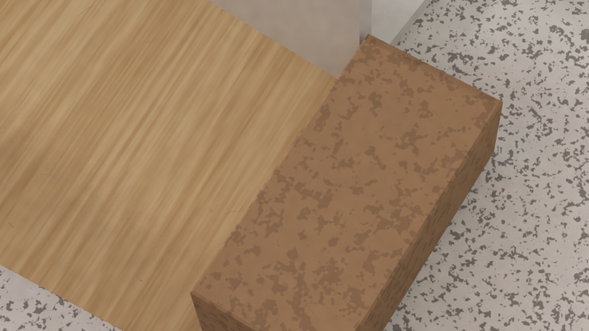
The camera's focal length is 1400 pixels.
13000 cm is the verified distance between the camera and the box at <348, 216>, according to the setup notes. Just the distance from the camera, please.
That 13000 cm doesn't fit this picture. I'd estimate 41 cm.

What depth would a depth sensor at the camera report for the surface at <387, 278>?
about 40 cm

